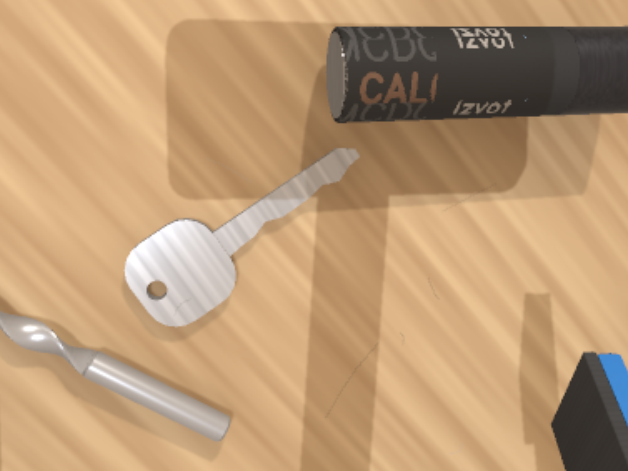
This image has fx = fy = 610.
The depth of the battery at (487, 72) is 111 millimetres.
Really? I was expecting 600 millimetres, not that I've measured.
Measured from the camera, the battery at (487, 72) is 111 millimetres away.
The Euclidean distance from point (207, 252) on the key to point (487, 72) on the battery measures 65 millimetres.
